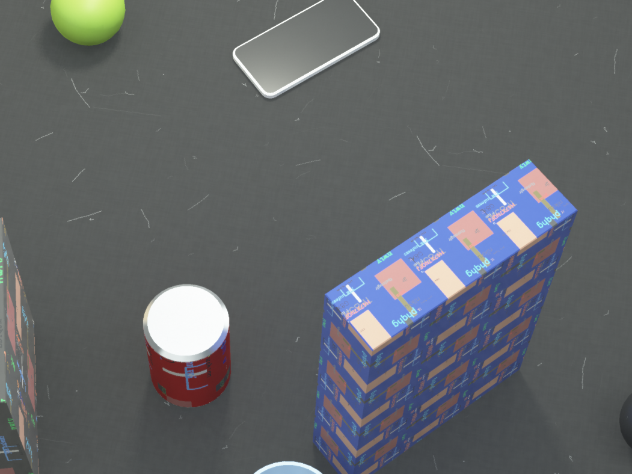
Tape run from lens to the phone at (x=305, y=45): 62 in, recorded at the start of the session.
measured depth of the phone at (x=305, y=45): 62 in.
